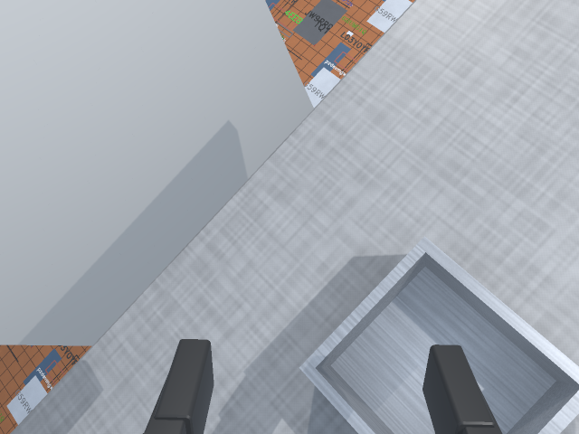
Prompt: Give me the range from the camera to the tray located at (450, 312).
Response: 24.8 cm

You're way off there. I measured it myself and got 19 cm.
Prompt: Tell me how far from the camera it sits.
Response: 19 cm

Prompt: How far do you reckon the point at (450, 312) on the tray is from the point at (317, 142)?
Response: 9.7 cm

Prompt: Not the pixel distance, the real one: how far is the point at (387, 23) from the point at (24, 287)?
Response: 70.6 cm

